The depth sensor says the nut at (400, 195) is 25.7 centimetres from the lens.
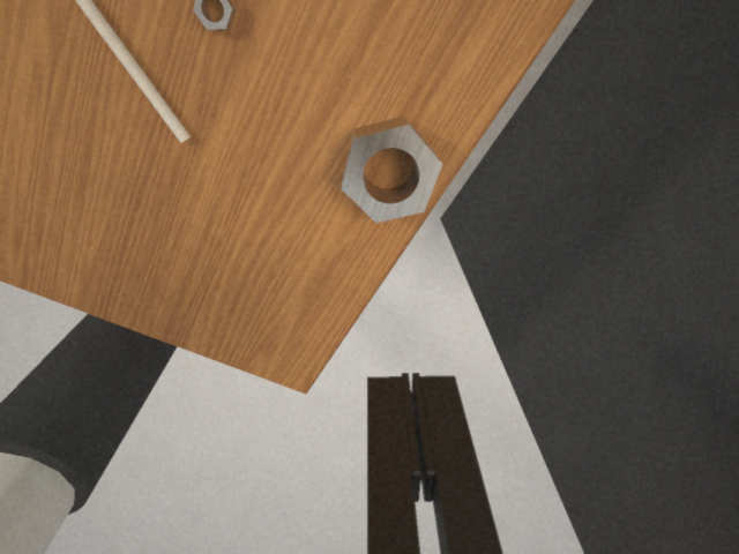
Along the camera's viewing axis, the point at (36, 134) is 25.1 centimetres out.
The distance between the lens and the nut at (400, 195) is 25.7 centimetres.
